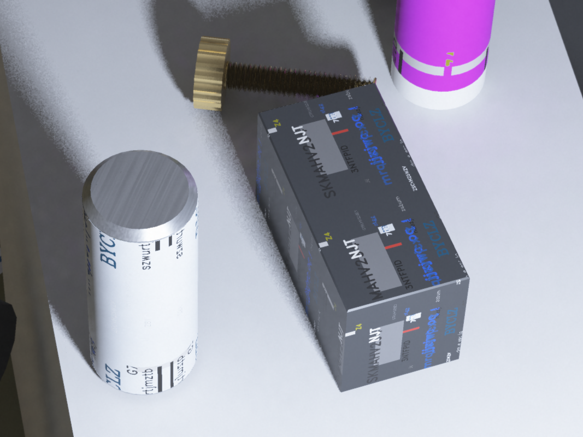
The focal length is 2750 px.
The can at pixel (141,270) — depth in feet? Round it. about 4 ft
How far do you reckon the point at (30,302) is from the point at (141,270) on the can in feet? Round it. about 1 ft
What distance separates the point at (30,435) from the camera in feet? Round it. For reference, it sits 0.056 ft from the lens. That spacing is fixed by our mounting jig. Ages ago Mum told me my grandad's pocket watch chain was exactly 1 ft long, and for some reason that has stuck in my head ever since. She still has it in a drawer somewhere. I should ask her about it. 0.056 ft can't be right. It looks like about 6 ft.
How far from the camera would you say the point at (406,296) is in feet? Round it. about 4 ft
